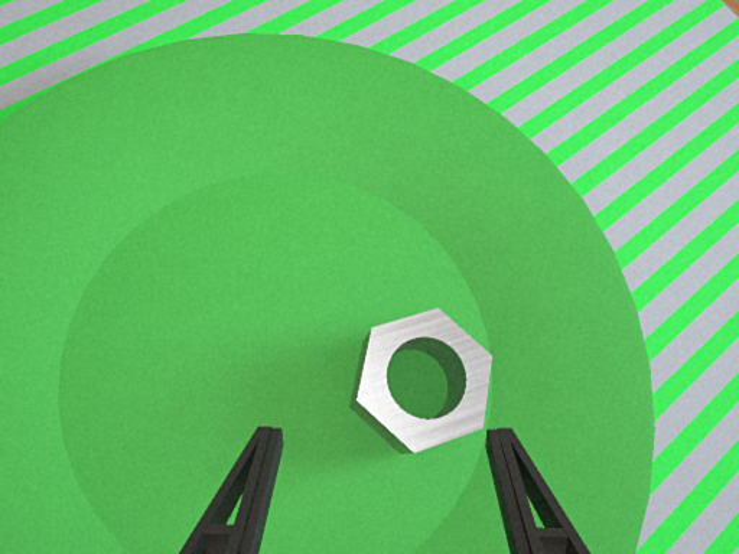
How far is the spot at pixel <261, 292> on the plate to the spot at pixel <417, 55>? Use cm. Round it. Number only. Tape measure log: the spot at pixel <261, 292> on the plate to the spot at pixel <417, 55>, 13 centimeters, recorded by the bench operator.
13
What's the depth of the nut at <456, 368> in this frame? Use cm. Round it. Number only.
20
